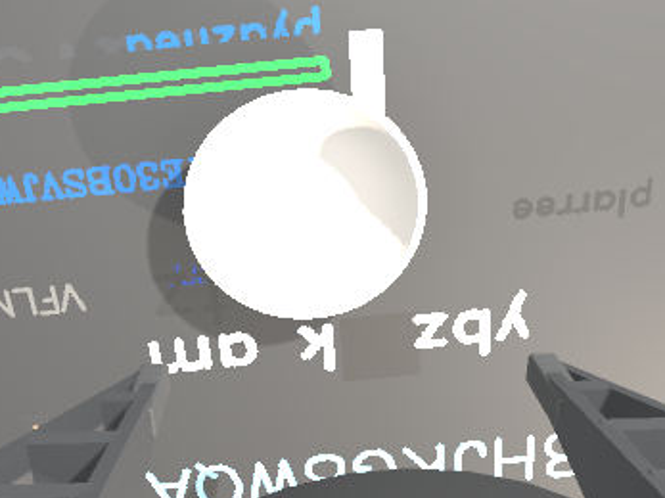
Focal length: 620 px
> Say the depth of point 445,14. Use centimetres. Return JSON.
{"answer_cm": 23.2}
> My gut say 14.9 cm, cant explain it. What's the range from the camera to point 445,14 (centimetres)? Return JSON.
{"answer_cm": 23.2}
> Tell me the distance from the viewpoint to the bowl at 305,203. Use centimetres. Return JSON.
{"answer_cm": 25.2}
